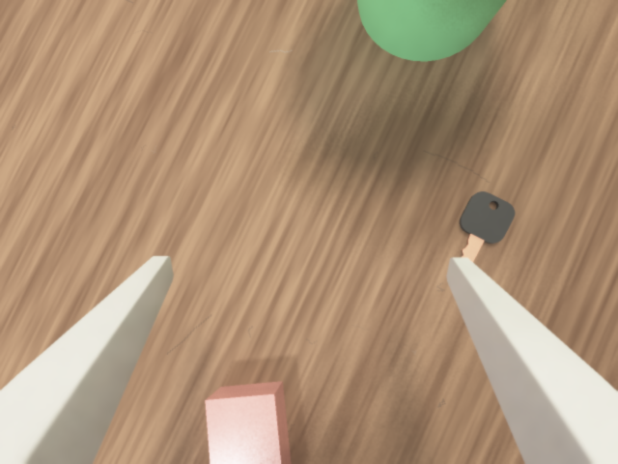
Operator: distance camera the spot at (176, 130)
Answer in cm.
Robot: 20 cm
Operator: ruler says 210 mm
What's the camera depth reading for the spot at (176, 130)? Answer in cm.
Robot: 21 cm
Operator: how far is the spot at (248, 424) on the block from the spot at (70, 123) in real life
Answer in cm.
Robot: 17.8 cm
